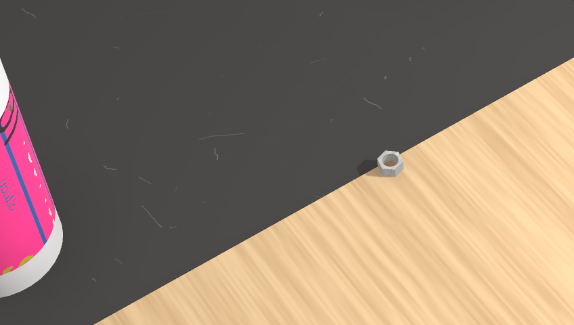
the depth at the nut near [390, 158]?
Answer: 60.3 cm
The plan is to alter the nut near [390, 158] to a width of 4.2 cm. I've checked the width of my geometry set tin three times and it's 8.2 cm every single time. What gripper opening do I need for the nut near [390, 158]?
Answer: 1 cm
